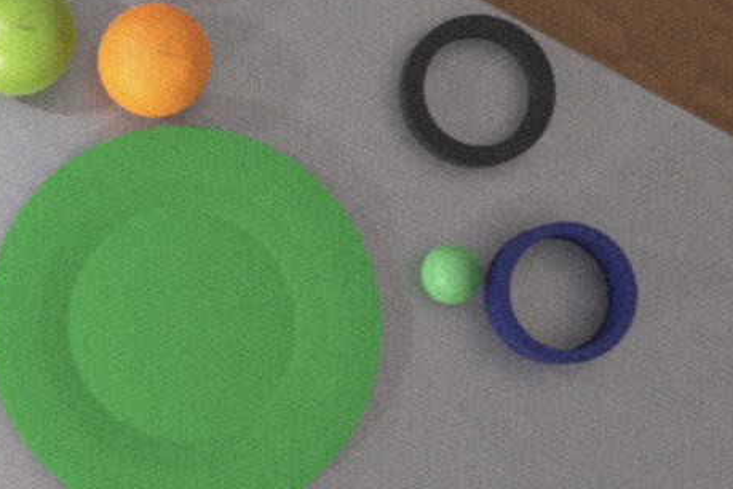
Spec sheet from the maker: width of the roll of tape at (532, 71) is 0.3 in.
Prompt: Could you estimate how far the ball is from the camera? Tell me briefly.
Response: 6ft, roughly.

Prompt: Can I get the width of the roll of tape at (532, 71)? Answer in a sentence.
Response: I think there's been a mix-up: it looks like 0.3ft, not 0.3 in.

